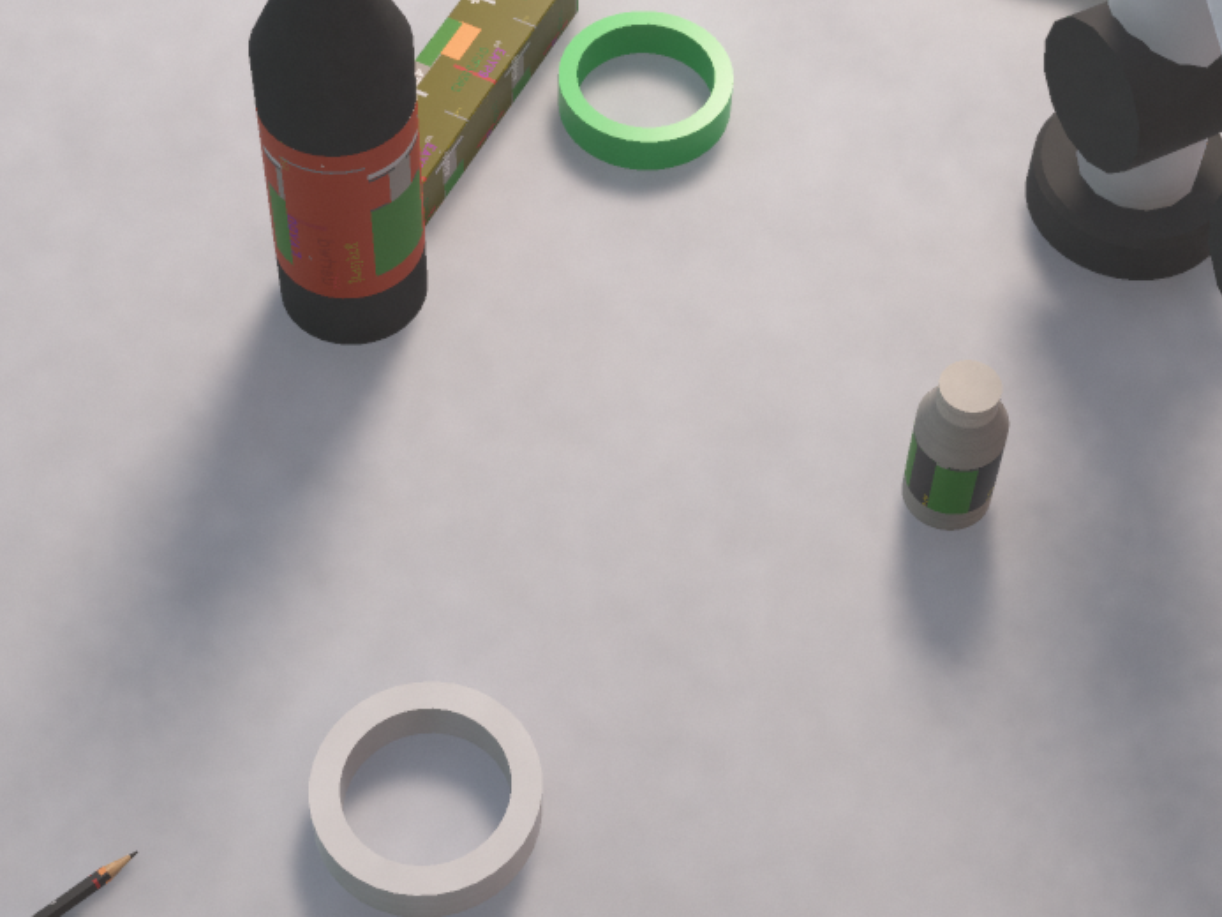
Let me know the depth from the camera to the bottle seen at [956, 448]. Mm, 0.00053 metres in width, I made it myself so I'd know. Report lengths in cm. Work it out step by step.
0.00053 metres can't be right, so I'll go by the picture.
Physical size ≈ 4.4 cm
Edges: (911, 435), (1003, 454)
Apparent size = sqrt((1003 - 911)^2 + (454 - 435)^2) = 94 px
Focal length ≈ 2550 px
Distance = focal length * physical size / apparent size = 2550 * 4.4 / 94 = 119.4 cm
